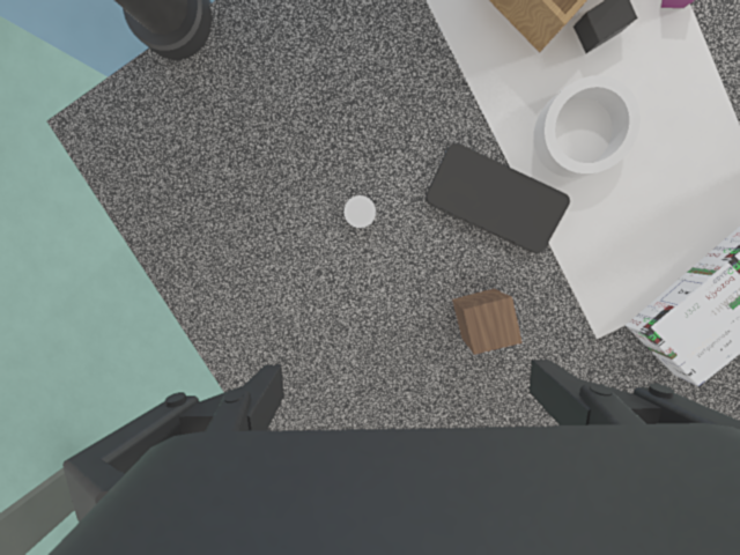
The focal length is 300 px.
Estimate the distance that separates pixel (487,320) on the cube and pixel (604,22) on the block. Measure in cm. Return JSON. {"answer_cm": 32.6}
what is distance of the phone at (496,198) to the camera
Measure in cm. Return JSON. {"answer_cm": 34.3}
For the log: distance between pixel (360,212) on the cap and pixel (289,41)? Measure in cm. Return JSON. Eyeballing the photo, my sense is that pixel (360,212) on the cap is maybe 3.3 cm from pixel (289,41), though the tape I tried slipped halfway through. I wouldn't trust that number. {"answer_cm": 20.9}
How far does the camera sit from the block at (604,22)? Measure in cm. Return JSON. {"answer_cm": 30}
